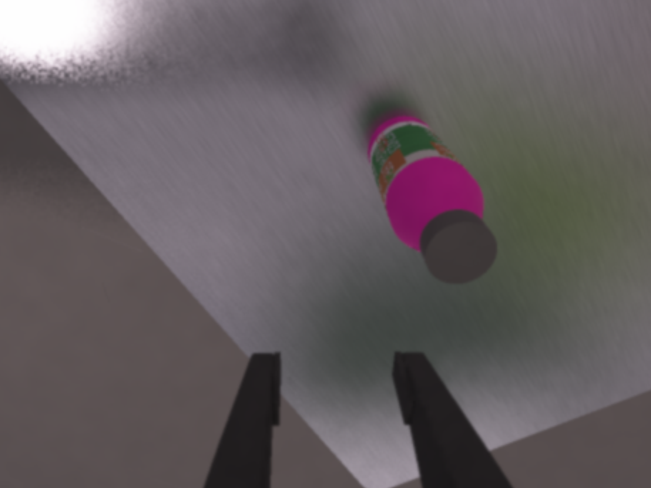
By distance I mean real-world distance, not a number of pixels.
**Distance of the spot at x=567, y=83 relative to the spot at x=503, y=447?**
34.8 cm

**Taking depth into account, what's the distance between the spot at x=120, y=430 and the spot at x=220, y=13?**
39 cm

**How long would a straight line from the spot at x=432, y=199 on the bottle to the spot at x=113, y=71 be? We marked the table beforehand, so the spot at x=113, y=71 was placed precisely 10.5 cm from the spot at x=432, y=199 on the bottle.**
10.5 cm

